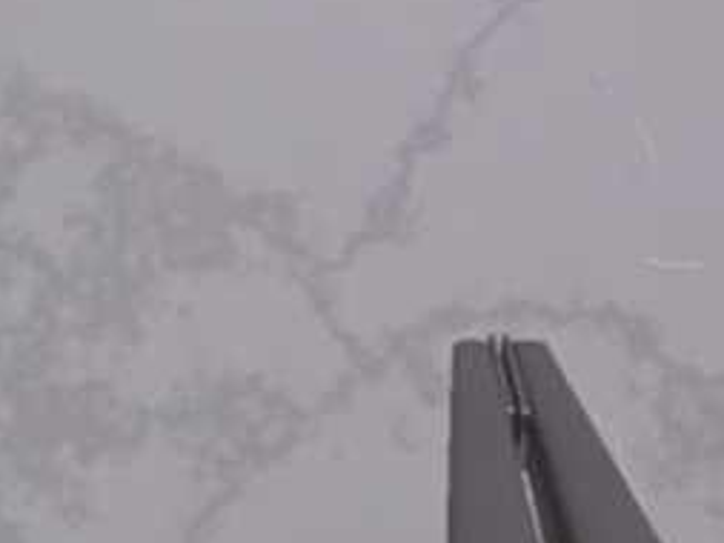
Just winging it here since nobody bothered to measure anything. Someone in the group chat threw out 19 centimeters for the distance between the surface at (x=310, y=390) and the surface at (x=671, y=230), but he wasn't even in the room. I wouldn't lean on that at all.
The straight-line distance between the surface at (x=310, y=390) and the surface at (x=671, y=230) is 7 centimeters.
